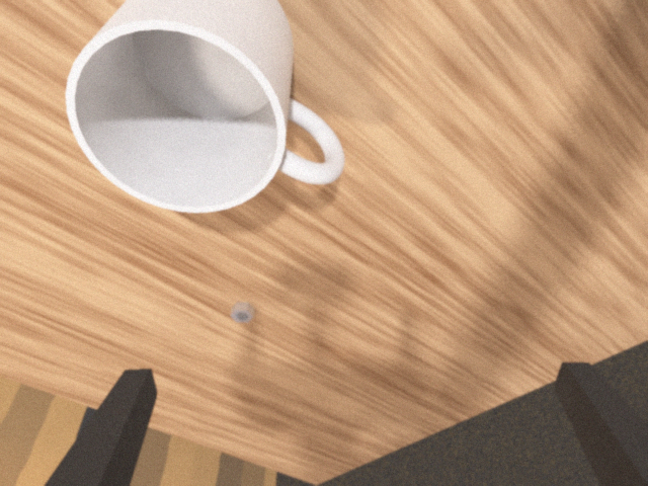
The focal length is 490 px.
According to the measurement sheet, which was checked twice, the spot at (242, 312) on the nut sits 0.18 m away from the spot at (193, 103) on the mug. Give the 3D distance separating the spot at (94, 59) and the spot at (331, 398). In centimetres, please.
40.1 centimeters.
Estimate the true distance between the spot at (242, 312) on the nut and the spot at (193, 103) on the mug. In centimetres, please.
18 centimeters.
